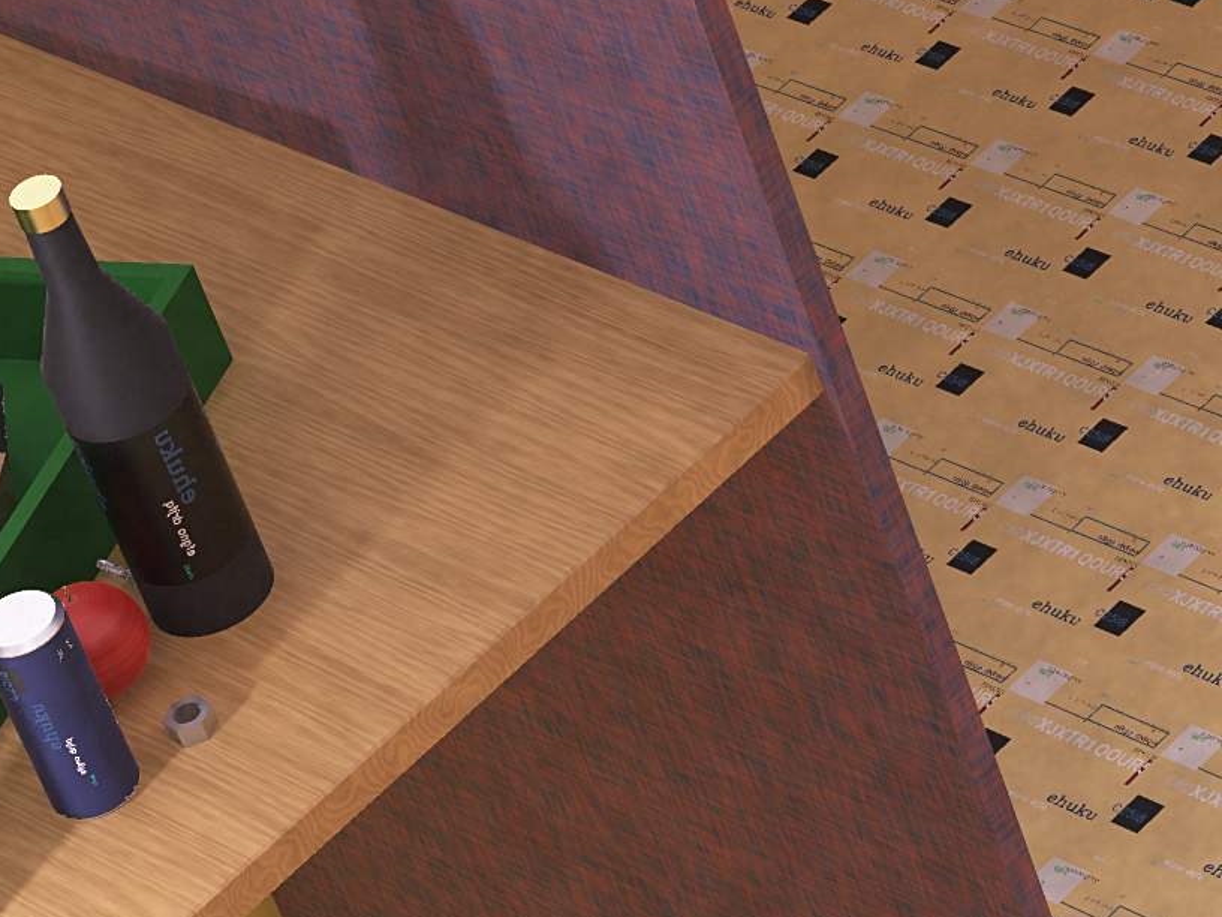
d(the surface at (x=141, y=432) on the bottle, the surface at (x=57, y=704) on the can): 0.17 m
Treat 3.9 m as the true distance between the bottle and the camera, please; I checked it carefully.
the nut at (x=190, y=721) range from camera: 3.94 m
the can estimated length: 0.14 m
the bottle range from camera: 3.9 m
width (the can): 0.05 m
